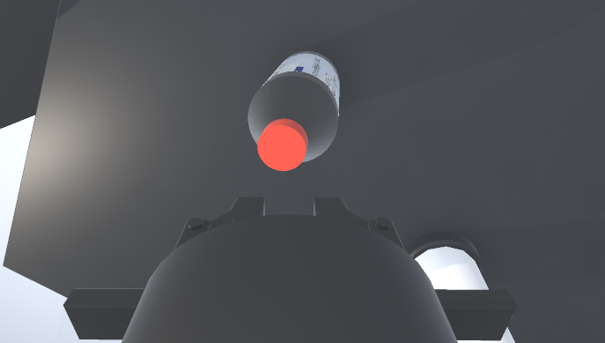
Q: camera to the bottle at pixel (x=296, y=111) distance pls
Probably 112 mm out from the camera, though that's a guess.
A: ~233 mm.
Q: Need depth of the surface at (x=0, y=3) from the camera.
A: ~595 mm.
